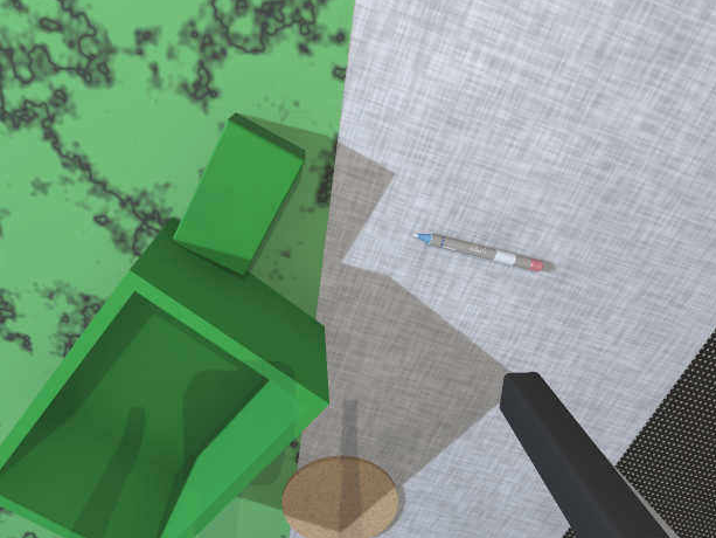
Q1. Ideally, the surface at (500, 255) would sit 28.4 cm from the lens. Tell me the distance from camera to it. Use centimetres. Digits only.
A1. 33.8

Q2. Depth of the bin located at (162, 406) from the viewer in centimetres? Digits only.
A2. 36.6

